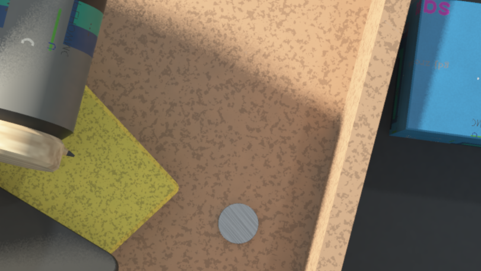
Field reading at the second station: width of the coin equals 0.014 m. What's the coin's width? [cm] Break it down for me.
Actual span ≈ 1.4 cm (given)
So the width is 1.4 cm.
